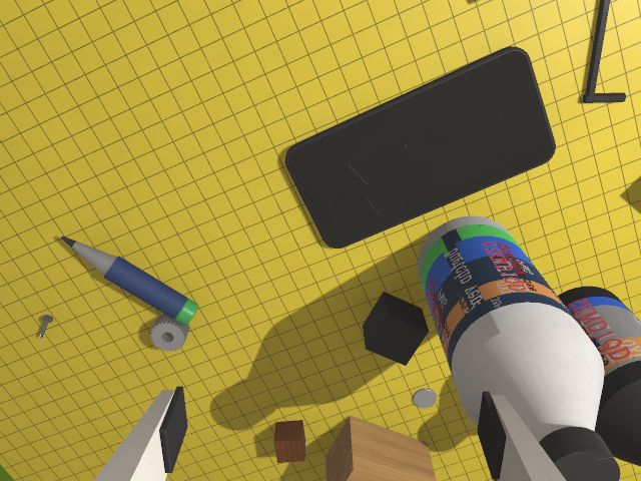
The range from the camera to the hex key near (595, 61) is 34 cm.
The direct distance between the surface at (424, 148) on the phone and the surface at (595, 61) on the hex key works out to 11 cm.
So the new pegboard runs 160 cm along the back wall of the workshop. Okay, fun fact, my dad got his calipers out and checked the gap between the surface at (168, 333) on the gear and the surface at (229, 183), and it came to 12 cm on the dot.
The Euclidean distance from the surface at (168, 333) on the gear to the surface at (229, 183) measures 12 cm.
